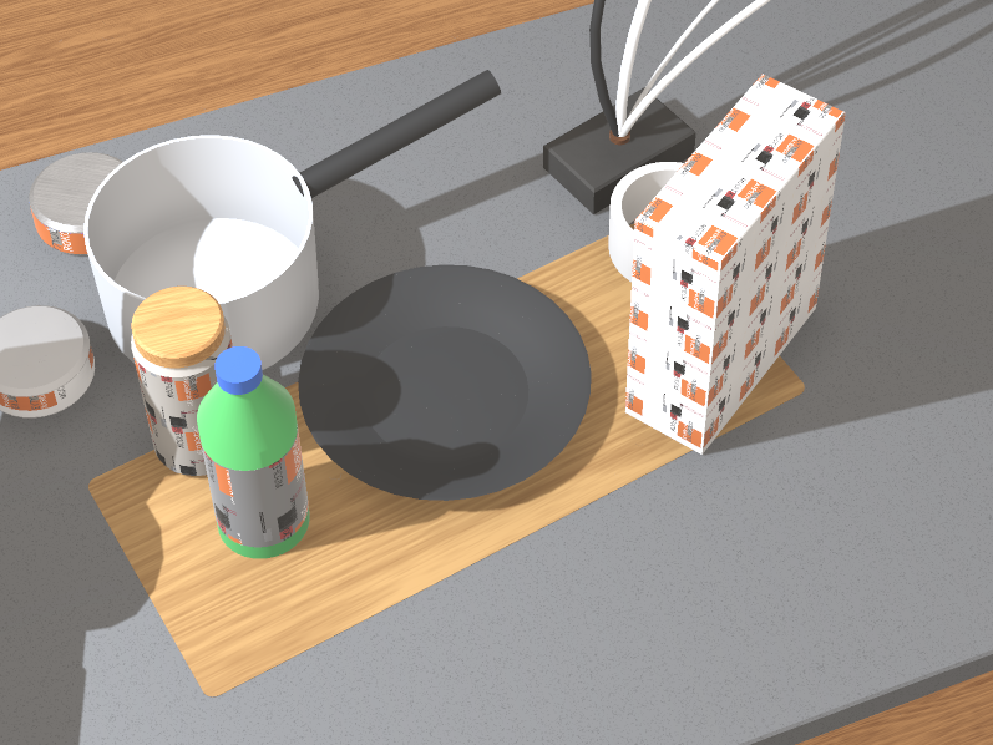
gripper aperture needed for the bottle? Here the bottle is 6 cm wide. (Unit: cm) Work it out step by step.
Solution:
Actual size ≈ 6.0 cm (as stated)
No estimate is needed, so the answer is 6.0 cm.
